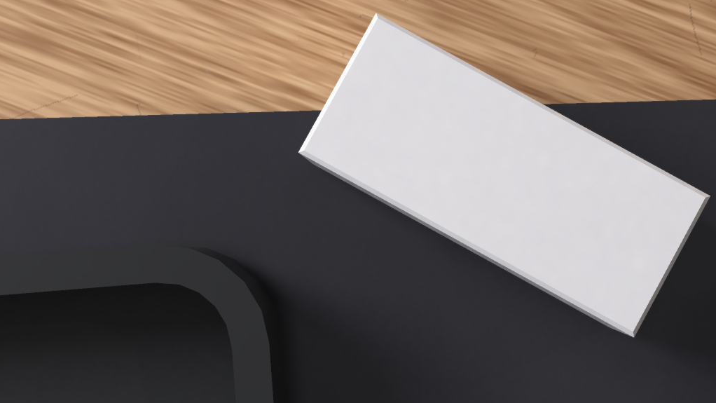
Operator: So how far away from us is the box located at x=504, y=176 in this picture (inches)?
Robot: 8.4
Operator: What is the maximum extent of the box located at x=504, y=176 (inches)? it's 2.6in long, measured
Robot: 2.6
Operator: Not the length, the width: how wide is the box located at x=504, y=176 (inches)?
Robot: 1.1
